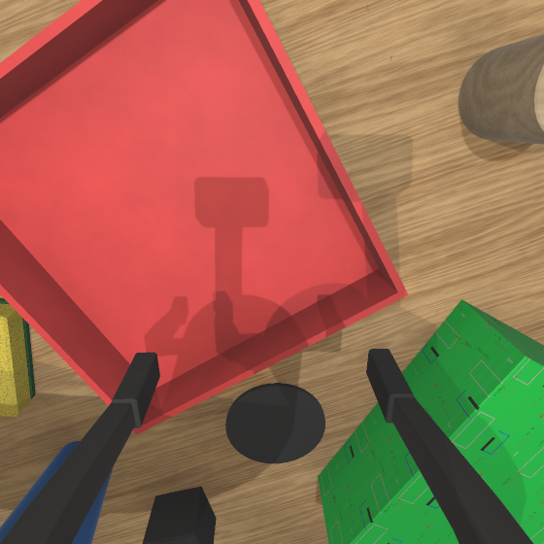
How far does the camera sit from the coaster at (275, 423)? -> 32.2 centimetres
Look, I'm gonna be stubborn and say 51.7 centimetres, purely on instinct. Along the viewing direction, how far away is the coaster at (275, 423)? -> 32.2 centimetres
